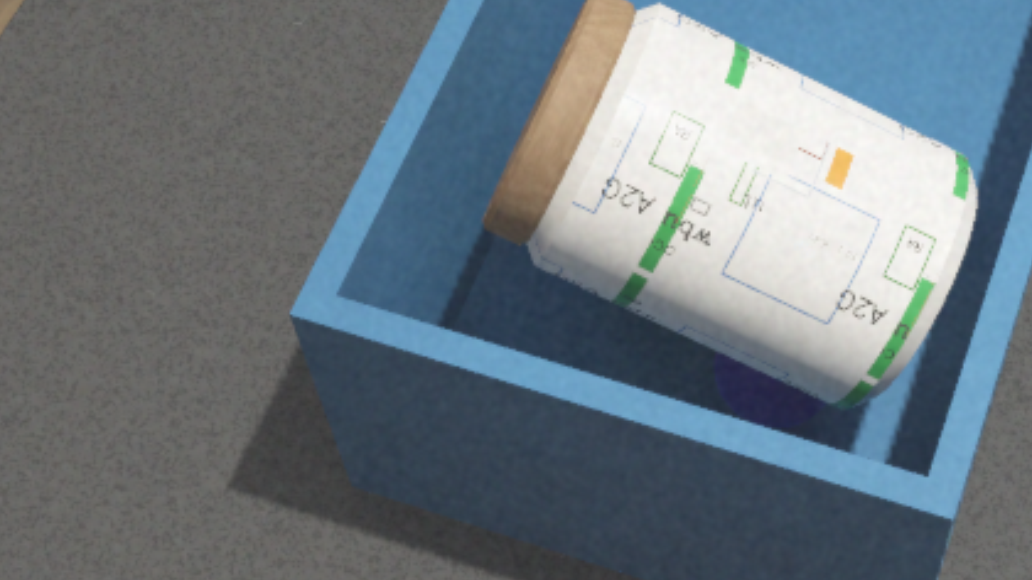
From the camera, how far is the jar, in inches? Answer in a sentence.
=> It's roughly 22.4 inches from the lens.
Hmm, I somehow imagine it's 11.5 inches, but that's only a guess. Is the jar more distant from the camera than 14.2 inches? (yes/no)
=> Yes.
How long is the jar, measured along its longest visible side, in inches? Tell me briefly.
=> Roughly 5.1 inches at its longest.
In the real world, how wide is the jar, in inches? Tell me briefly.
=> roughly 3.3 inches
